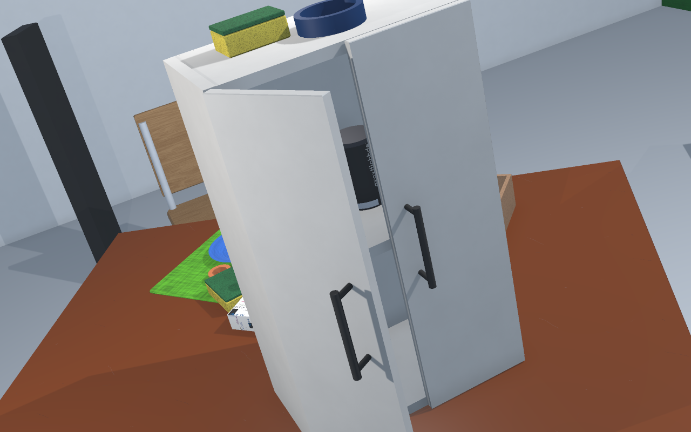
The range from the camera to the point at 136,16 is 165.2 in.
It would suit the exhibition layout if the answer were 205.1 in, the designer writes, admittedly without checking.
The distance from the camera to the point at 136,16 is 165.2 in.
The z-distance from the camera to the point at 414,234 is 44.4 in.
